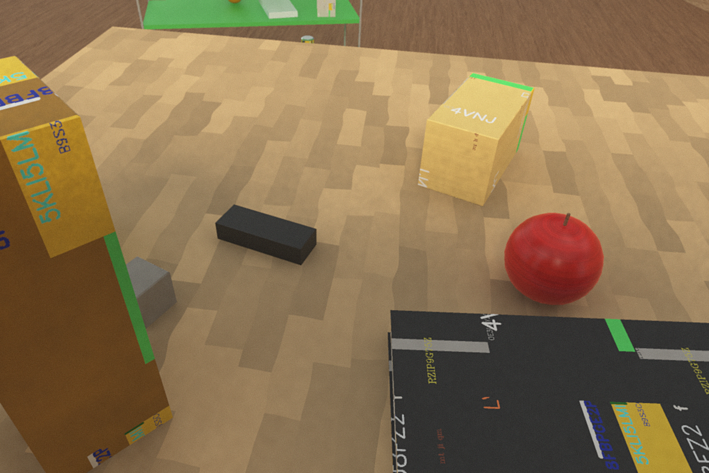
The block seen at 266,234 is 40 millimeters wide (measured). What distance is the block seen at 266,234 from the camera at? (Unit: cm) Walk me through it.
True size ≈ 4.0 cm (your figure)
Edge pixels: (259, 252), (271, 215)
Size in pixels = √((271 − 259)² + (252 − 215)²) = 39 px
Focal length ≈ 550 px
Depth = focal length × true size ÷ size in pixels = 550 × 4.0 ÷ 39 = 56.4 cm
